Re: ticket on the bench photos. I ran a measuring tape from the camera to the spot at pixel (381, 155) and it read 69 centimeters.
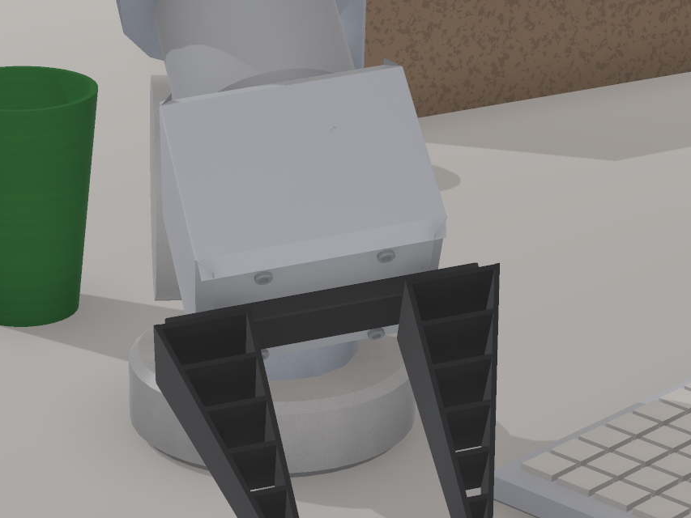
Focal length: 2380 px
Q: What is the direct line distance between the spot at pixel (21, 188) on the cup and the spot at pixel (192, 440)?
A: roughly 51.3 centimeters
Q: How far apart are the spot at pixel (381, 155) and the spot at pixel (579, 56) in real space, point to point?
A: roughly 95.4 centimeters
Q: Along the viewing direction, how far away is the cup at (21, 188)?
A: roughly 118.2 centimeters
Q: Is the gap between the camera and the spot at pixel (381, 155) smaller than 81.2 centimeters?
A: yes
